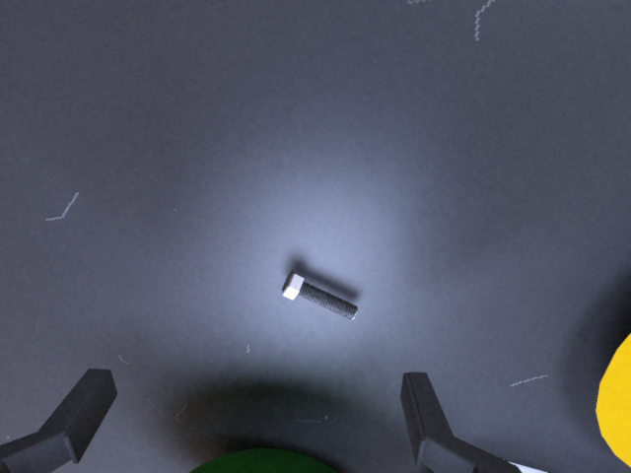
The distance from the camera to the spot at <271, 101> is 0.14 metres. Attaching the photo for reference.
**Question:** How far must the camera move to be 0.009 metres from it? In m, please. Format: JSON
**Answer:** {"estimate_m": 0.131}

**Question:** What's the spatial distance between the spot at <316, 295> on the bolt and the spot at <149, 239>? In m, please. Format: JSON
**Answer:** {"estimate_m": 0.085}

